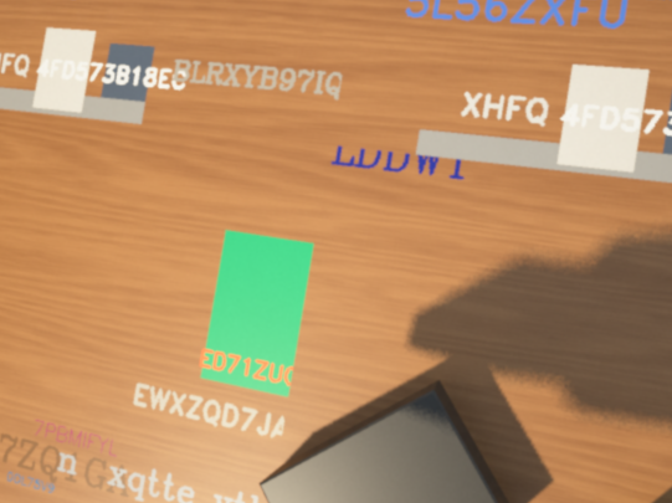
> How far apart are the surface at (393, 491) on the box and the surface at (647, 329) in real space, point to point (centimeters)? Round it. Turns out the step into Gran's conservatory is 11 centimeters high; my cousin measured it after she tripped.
Around 10 centimeters, point to point.
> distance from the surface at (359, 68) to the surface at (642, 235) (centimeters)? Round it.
Roughly 12 centimeters in a straight line.
